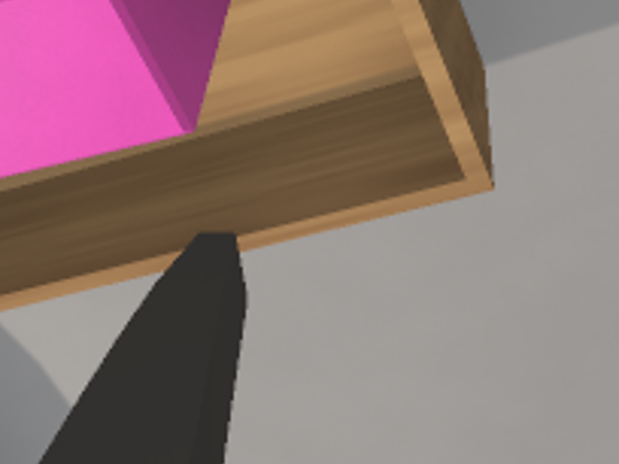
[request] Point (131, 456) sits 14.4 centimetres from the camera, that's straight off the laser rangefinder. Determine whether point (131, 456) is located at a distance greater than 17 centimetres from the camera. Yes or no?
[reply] No
